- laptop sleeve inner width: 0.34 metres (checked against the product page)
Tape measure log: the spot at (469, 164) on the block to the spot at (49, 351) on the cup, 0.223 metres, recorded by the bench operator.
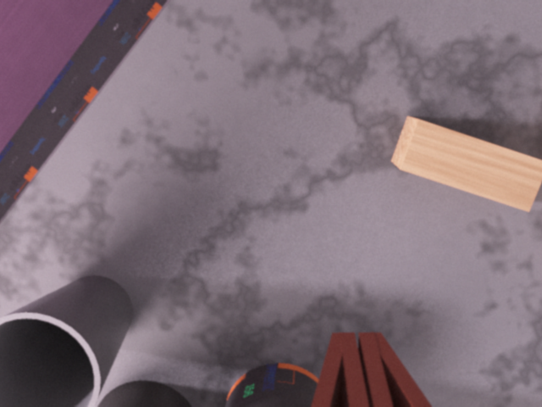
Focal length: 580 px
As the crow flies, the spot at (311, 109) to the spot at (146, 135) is 0.084 metres.
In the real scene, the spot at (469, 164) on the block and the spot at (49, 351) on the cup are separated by 0.223 metres, point to point.
